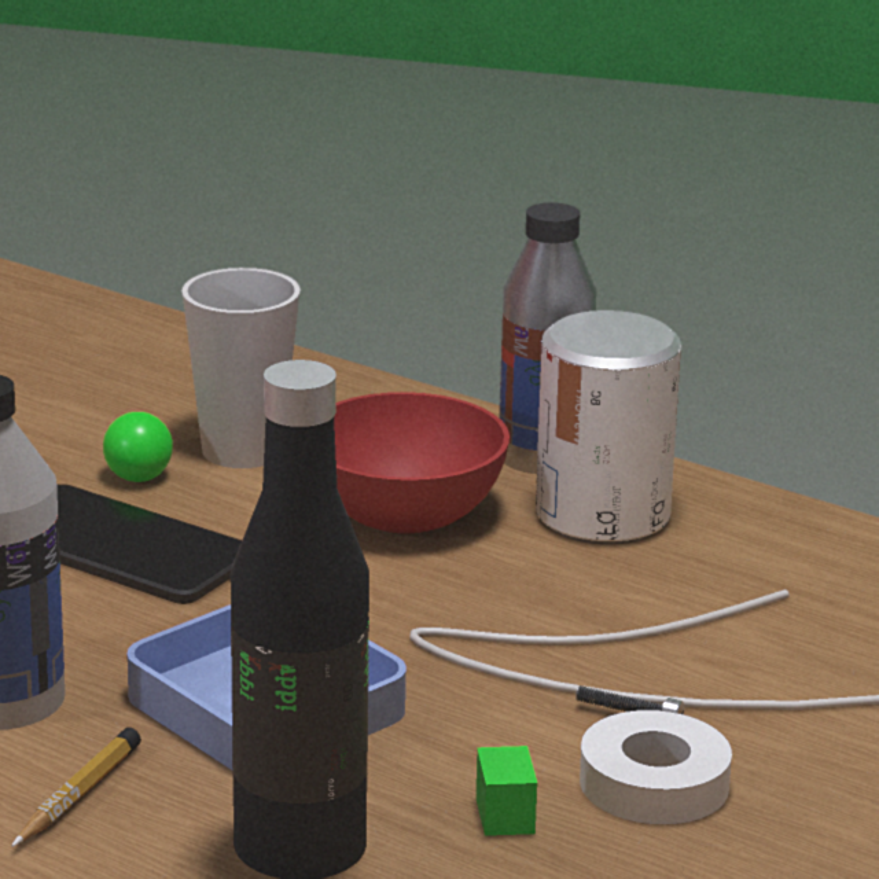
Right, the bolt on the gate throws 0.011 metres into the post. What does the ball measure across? 0.04 metres
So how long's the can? 0.13 metres
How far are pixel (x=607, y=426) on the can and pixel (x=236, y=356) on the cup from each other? 0.22 metres
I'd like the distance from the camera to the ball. 1.59 metres
